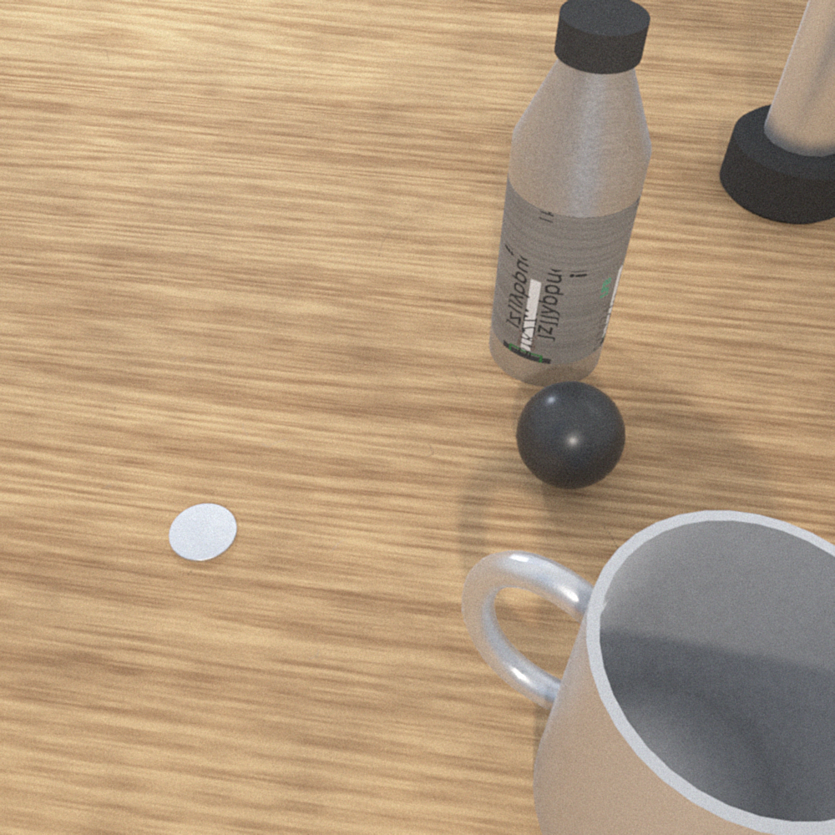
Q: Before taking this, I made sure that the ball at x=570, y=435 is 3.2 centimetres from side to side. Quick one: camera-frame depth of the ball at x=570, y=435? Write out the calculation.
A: Physical size ≈ 3.2 cm (as stated)
Edges: (516, 435), (624, 435)
Size in pixels = 624 − 516 = 108 px
Focal length ≈ 870 px
Distance from the camera = focal length × physical size ÷ size in pixels = 870 × 3.2 ÷ 108 = 25.8 cm
